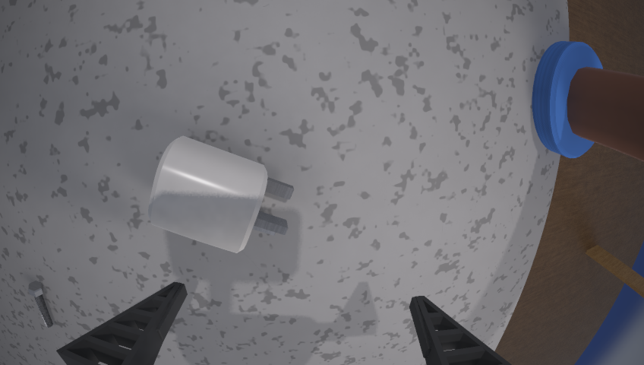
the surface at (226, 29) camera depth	125 mm
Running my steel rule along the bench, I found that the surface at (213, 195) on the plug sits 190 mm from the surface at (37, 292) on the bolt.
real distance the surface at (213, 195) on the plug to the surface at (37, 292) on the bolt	190 mm
